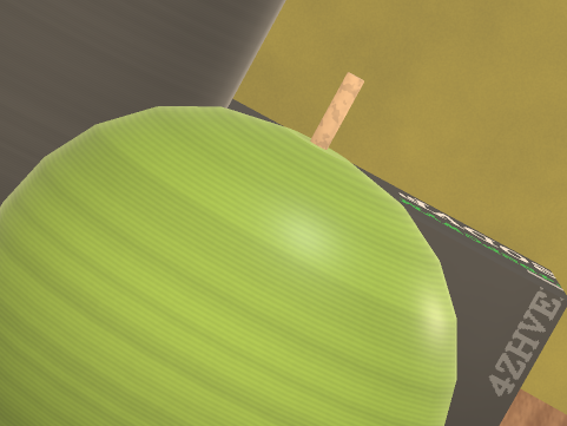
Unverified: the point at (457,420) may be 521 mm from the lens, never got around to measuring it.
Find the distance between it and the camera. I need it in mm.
About 627 mm

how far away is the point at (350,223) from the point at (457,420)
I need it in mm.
About 269 mm

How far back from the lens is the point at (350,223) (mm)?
About 363 mm

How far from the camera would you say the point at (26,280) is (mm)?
About 362 mm

